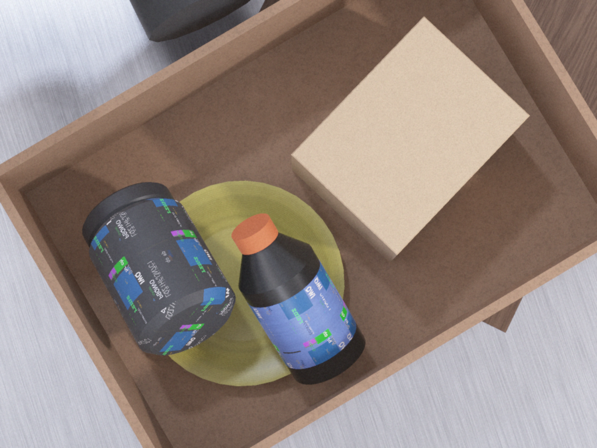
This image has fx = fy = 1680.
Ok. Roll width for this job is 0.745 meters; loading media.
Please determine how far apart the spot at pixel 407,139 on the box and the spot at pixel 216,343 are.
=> 0.216 meters.
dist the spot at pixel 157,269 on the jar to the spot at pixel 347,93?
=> 0.22 meters.
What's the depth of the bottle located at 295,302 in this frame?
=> 1.158 meters.
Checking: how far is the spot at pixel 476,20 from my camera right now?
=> 1.274 meters.
